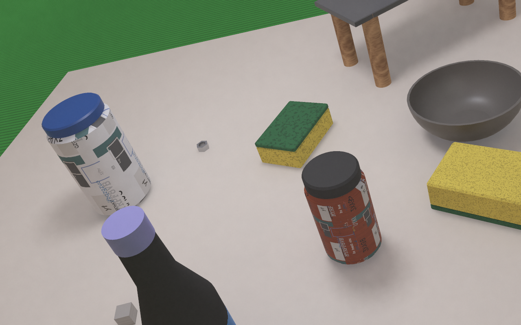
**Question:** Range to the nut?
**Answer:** 822 millimeters

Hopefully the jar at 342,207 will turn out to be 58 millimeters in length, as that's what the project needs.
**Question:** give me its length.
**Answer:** 117 millimeters

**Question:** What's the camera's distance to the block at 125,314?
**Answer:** 602 millimeters

